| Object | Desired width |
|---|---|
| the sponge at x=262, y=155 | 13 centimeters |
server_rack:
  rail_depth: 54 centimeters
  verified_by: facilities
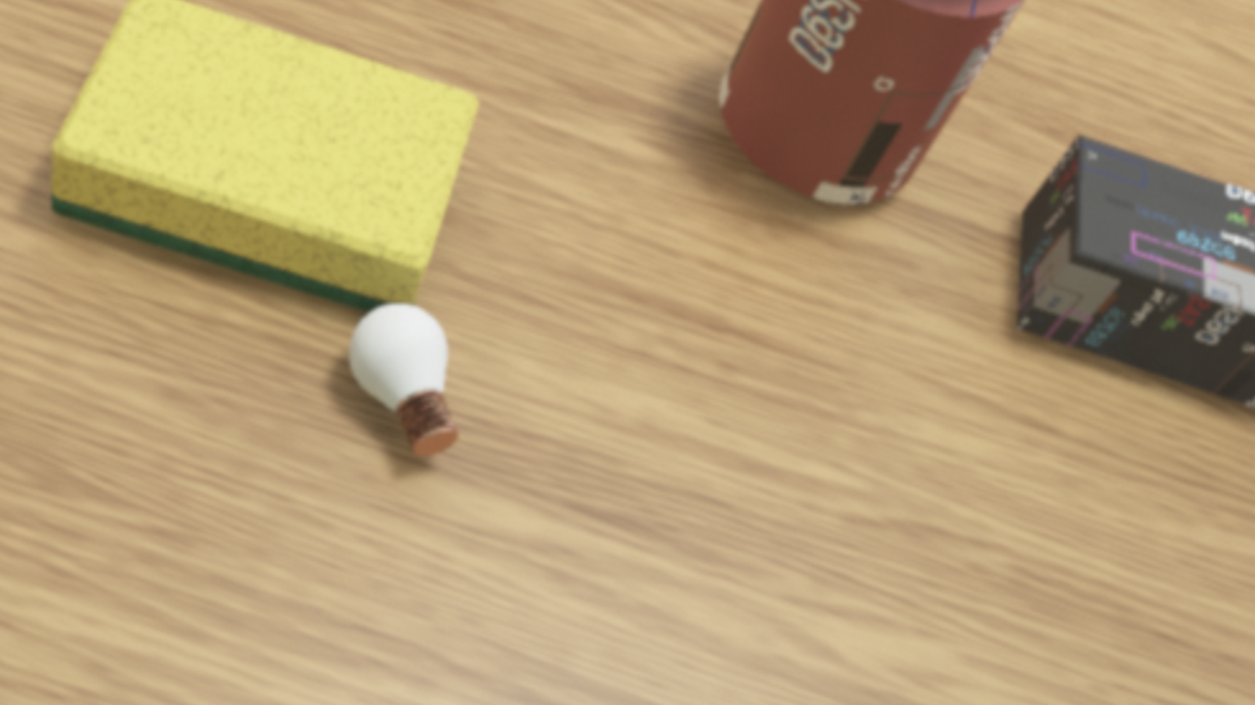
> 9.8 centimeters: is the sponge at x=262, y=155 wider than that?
no
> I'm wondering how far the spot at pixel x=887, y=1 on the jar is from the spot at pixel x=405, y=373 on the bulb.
Taking depth into account, the spot at pixel x=405, y=373 on the bulb and the spot at pixel x=887, y=1 on the jar are 15.4 centimeters apart.
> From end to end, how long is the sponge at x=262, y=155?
The span of the sponge at x=262, y=155 along its longest direction is 9.4 centimeters.
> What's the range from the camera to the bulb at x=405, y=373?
The bulb at x=405, y=373 is at a depth of 41.1 centimeters.
